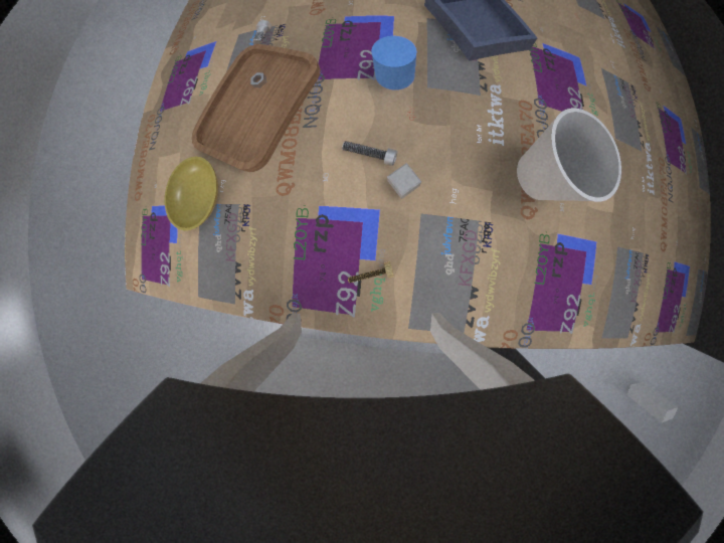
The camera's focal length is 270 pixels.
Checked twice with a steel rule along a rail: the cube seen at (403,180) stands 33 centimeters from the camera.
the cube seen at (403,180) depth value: 33 centimeters
